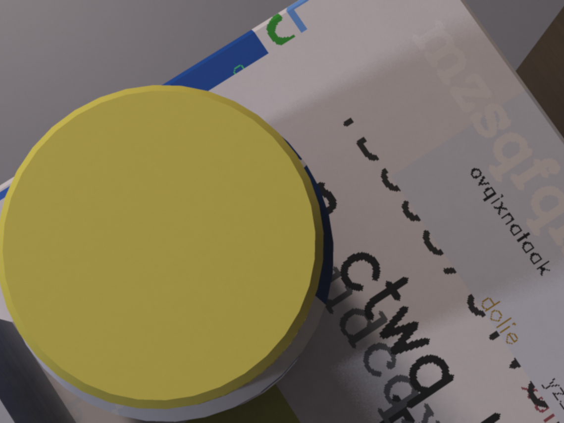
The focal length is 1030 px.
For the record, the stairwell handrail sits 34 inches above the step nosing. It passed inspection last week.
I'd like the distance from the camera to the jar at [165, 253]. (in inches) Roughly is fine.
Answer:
9
